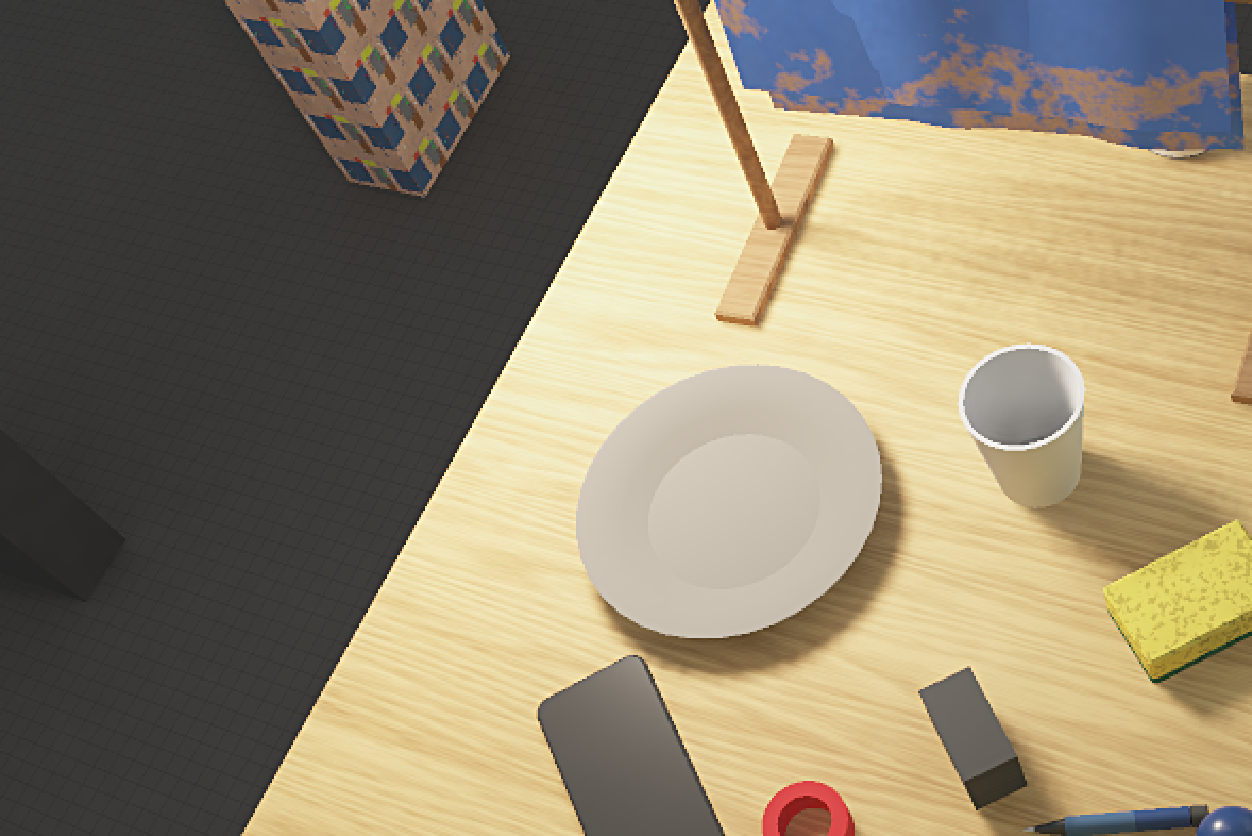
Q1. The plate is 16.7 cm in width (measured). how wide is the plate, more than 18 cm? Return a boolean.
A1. false

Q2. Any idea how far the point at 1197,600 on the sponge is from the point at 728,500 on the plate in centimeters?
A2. about 26 cm

